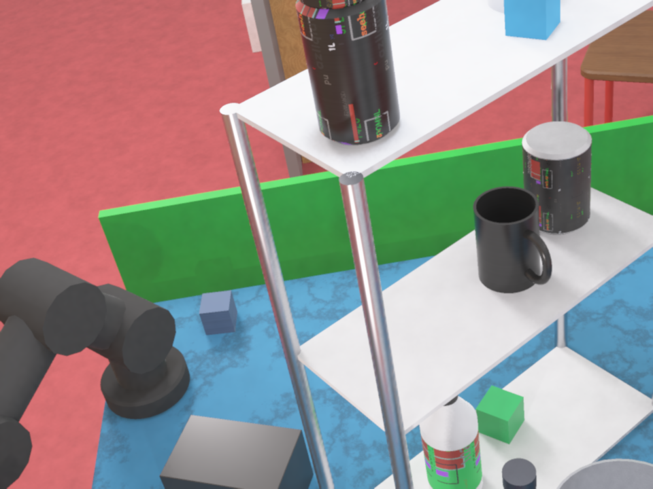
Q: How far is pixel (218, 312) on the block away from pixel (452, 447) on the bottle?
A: 49.6 centimeters
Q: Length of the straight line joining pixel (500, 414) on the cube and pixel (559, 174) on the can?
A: 34.9 centimeters
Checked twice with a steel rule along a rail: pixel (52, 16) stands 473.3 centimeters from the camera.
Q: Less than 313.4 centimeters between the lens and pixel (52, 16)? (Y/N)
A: N
